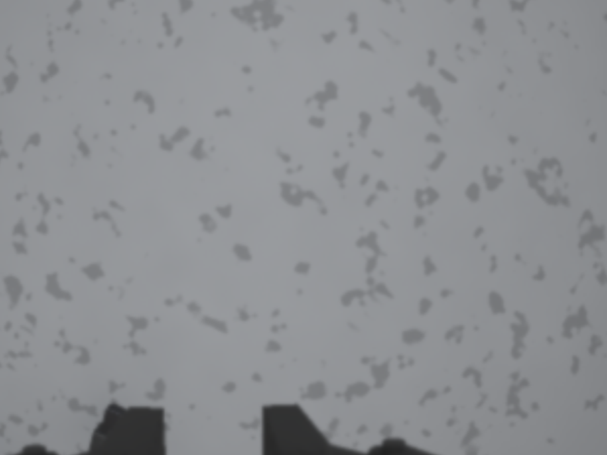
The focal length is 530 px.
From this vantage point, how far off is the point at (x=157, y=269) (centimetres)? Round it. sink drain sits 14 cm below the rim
21 cm
